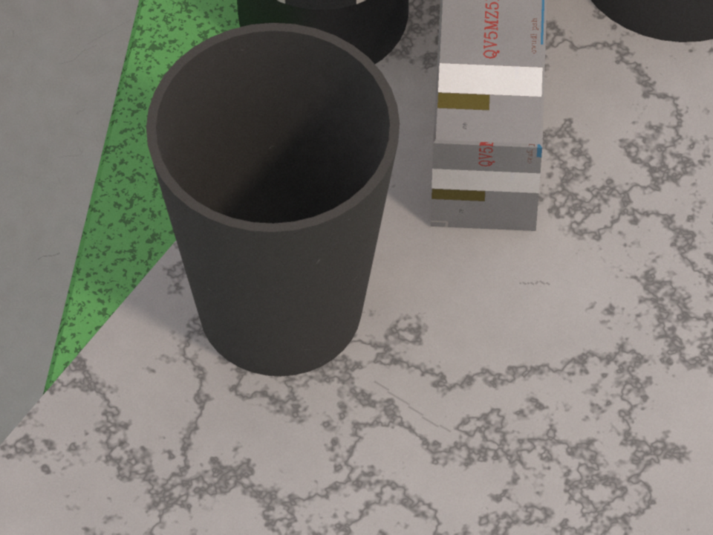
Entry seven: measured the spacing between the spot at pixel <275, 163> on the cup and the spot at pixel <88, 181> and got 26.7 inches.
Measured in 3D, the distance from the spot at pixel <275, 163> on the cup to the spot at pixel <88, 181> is 26.7 inches.
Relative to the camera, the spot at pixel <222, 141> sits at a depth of 34.9 inches.
